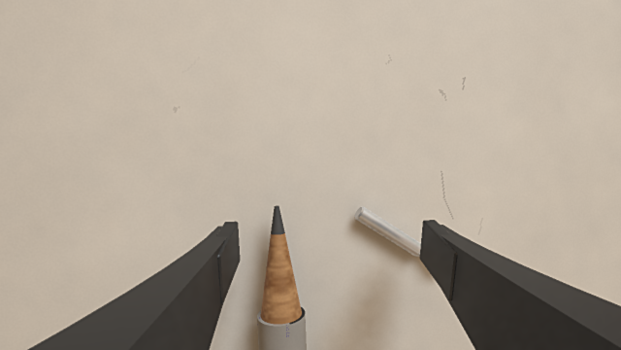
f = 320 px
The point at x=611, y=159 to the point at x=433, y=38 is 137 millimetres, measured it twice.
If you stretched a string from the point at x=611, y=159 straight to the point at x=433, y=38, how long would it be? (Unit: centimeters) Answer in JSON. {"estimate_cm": 13.7}
